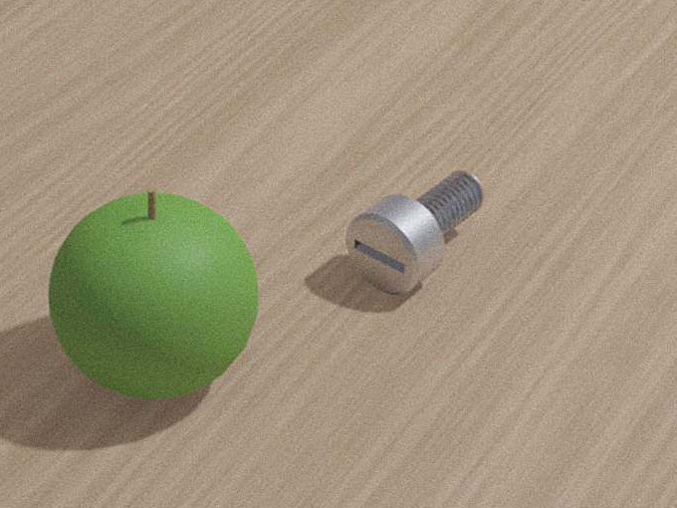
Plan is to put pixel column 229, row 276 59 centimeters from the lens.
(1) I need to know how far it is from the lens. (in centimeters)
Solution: 55.9 centimetres
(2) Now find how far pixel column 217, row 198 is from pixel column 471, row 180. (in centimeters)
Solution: 9.2 centimetres
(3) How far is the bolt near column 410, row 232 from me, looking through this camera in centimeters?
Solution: 61.4 centimetres
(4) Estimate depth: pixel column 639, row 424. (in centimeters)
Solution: 58.7 centimetres
